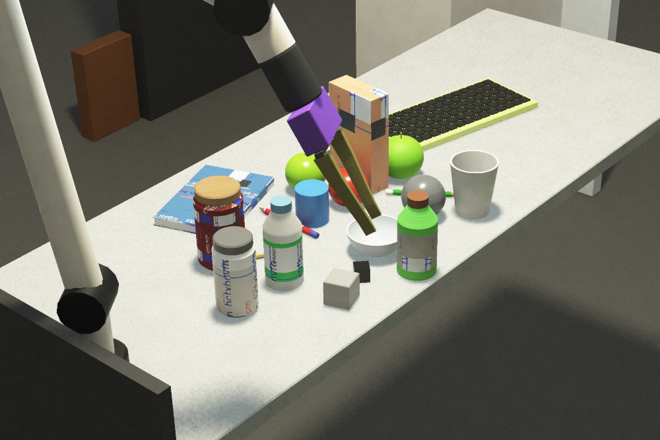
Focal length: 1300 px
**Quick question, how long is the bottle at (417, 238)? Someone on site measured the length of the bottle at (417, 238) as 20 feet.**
20 feet can't be right. It looks like about 0.4 feet.

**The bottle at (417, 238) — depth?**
~6 feet

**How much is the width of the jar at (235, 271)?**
~0.2 feet

